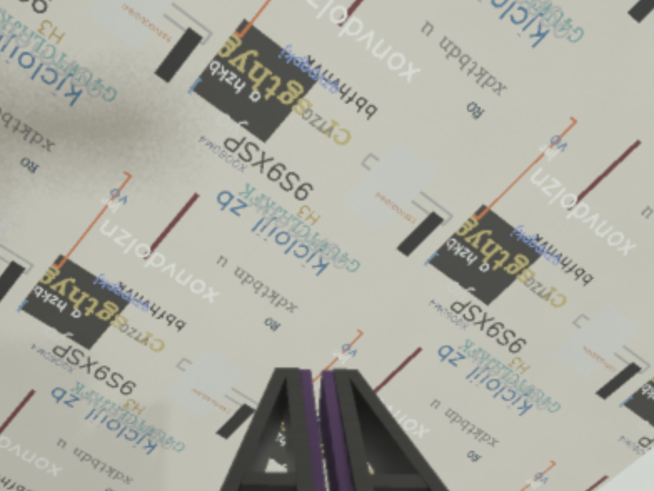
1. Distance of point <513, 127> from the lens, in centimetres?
16.2 centimeters
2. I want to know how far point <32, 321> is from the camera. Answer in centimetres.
17 centimeters
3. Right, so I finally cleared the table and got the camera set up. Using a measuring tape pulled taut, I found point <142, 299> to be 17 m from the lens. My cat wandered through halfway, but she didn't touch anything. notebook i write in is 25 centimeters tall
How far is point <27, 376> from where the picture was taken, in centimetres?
17.6 centimeters
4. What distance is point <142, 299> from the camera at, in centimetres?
It looks closer to 17 centimeters, so I'd double-check that 17 m.
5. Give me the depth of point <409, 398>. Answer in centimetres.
19.1 centimeters
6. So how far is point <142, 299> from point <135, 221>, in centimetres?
1.9 centimeters
